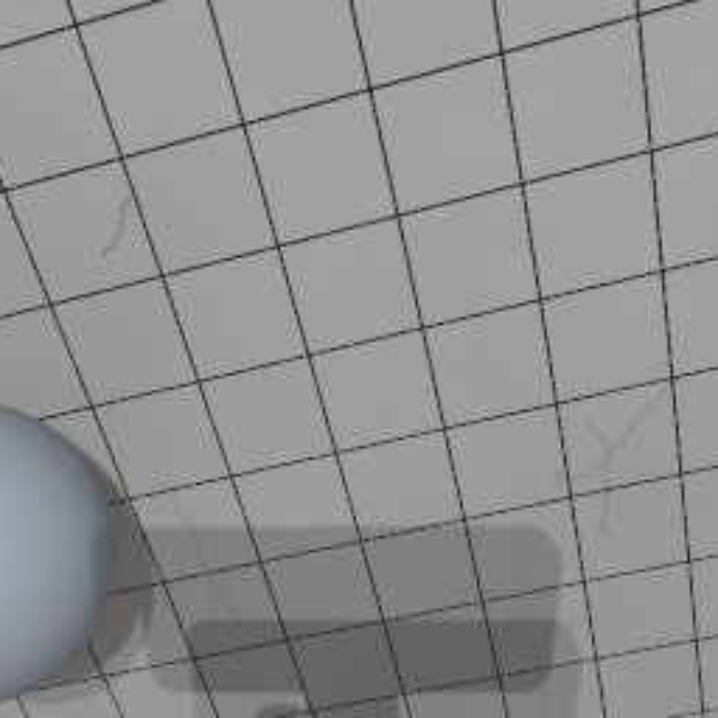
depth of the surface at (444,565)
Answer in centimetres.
Somewhere near 17 cm.
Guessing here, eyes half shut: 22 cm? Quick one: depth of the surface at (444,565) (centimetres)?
It's 17 cm away.
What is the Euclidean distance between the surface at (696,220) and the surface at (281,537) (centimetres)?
Estimated: 8 cm.
